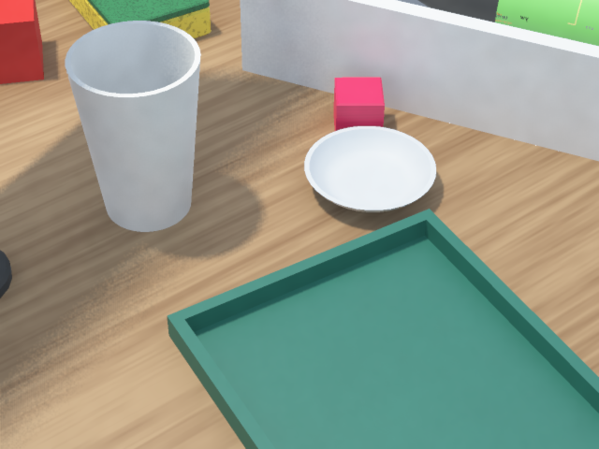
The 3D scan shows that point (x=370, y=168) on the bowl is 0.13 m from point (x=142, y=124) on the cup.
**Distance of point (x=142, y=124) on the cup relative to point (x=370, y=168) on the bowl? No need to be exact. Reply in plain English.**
Taking depth into account, point (x=370, y=168) on the bowl and point (x=142, y=124) on the cup are 0.13 m apart.

